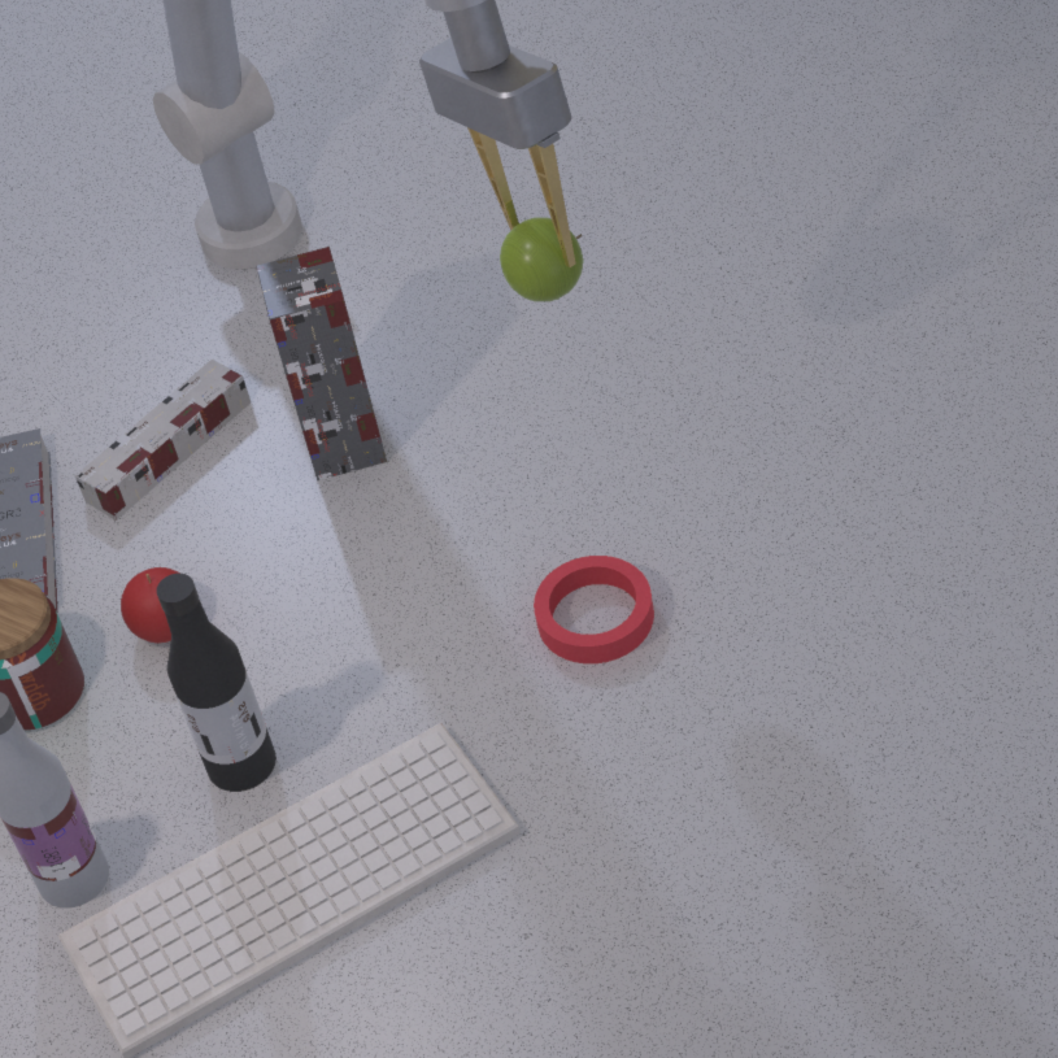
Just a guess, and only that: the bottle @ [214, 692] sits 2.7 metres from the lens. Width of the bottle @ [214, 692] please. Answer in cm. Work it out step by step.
Distance ≈ 193.5 cm
Edges: (175, 694), (244, 669)
Size in the image = sqrt((244 - 175)^2 + (694 - 669)^2) = 73 px
Focal length ≈ 2410 px
Physical size = distance * size in the image / focal length = 193.5 * 73 / 2410 = 5.9 cm
